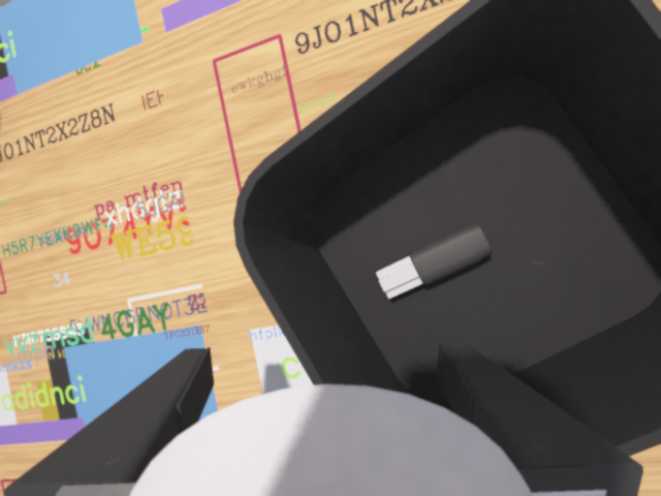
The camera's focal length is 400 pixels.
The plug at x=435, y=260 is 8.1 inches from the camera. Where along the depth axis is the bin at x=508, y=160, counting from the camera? 8.2 inches
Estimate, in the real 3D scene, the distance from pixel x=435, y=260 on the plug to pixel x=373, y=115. 3.3 inches
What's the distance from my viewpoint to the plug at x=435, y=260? 8.1 inches
